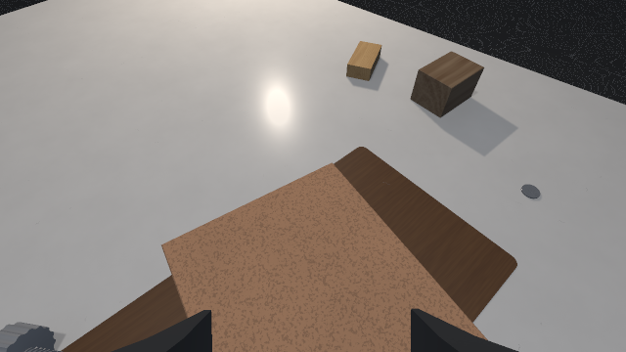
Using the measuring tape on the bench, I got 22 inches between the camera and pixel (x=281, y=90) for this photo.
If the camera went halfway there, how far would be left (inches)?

11 inches

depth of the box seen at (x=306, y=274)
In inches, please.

about 9.3 inches

